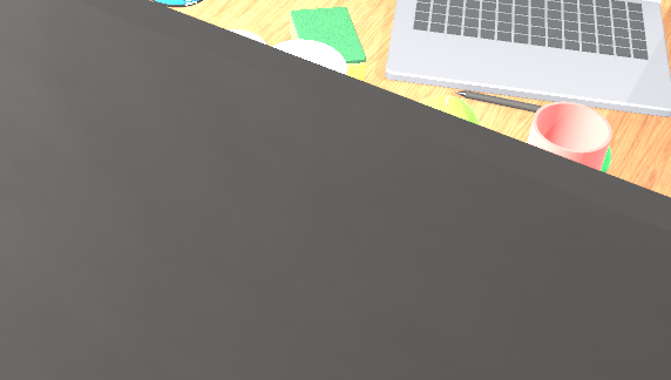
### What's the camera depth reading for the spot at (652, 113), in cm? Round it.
About 119 centimeters from the camera.

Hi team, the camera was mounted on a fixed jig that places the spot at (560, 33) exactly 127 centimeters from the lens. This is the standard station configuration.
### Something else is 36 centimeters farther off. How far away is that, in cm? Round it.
That comes to 163 centimeters.

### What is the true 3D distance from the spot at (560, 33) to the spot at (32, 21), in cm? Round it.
82 centimeters

